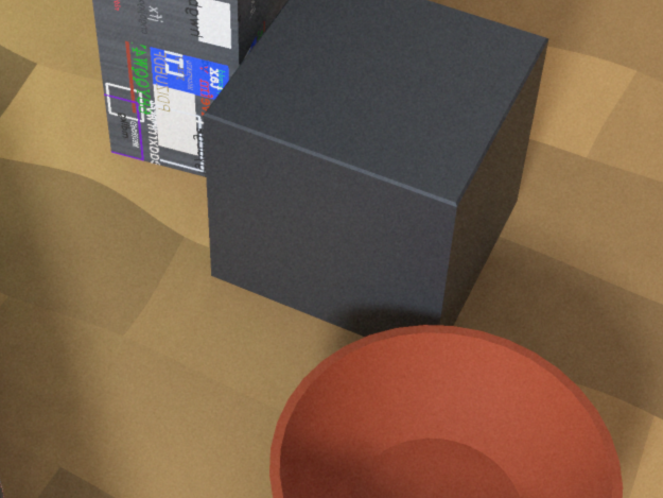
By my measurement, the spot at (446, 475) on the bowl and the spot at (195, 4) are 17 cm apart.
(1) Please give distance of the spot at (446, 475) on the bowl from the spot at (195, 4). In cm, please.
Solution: 17 cm
